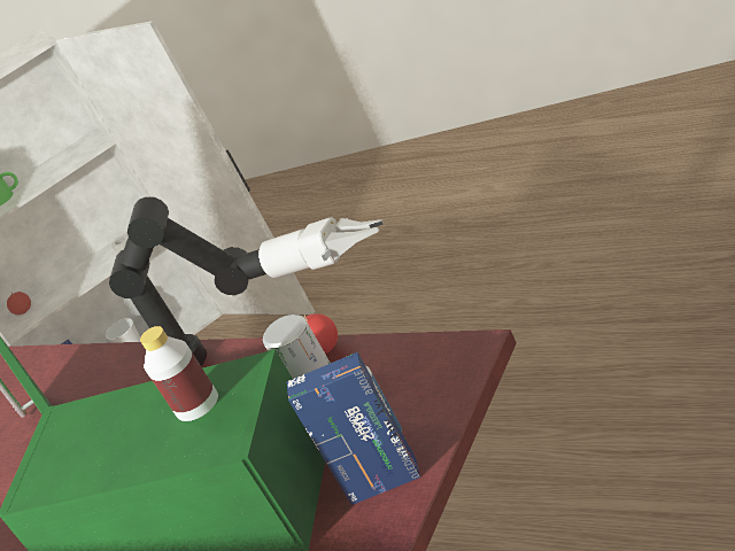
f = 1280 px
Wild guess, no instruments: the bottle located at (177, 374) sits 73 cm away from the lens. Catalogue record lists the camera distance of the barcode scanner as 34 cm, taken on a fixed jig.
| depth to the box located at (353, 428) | 153 cm. |
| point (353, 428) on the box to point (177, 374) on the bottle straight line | 22 cm. |
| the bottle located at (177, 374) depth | 154 cm. |
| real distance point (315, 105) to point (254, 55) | 25 cm. |
